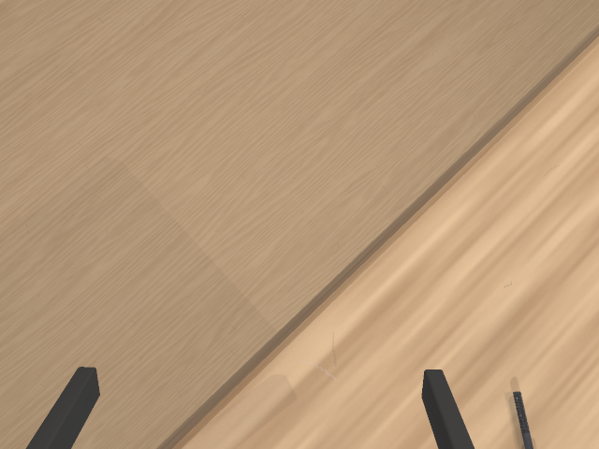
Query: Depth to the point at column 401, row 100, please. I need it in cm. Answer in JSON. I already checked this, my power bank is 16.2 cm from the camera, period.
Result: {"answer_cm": 104.3}
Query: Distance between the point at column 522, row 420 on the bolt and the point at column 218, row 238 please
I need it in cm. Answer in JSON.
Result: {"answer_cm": 79.4}
